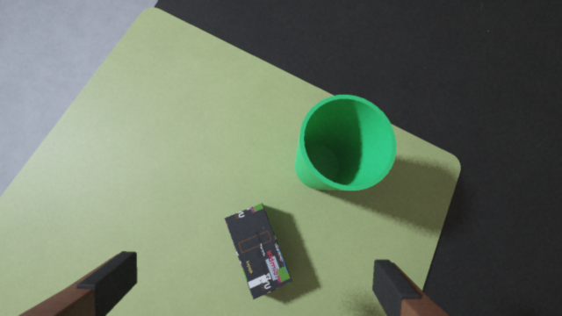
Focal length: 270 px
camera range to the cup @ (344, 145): 9.6 inches.
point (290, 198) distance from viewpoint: 10.1 inches.
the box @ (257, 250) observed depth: 8.7 inches.
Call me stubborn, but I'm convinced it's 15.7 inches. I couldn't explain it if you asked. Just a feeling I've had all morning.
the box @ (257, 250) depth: 8.7 inches.
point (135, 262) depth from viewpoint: 4.7 inches.
